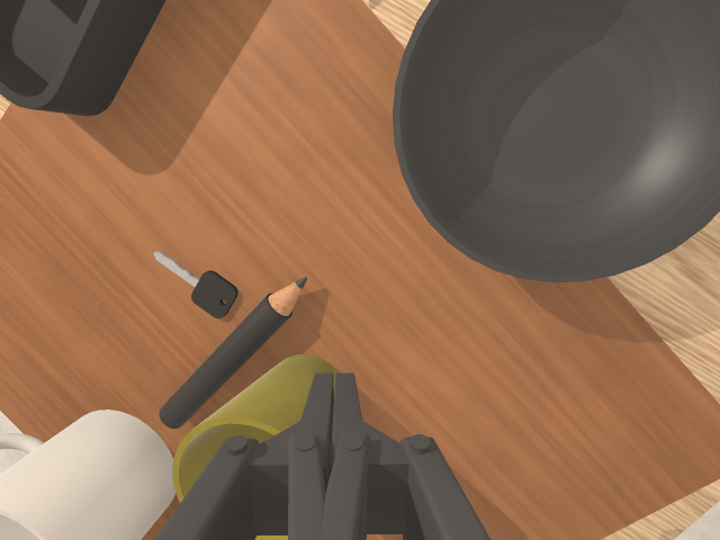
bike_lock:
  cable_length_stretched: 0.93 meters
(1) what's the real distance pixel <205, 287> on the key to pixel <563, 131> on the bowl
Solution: Somewhere around 0.208 meters.
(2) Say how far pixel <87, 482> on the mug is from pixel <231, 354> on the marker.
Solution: About 0.107 meters.
